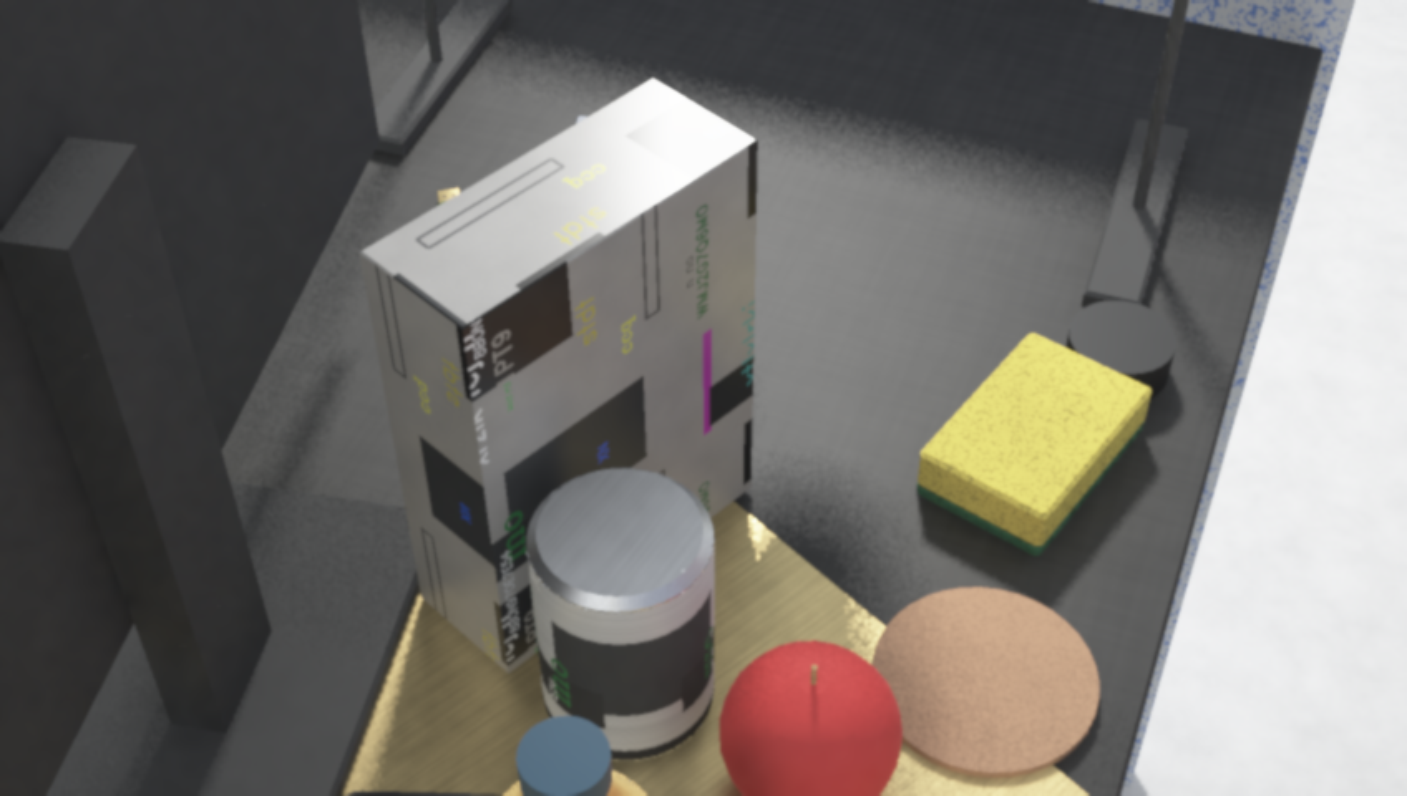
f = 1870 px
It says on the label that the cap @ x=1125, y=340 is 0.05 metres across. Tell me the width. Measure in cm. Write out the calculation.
Real size = 5.0 cm (your figure)
There's nothing to calculate: the width is 5.0 cm.
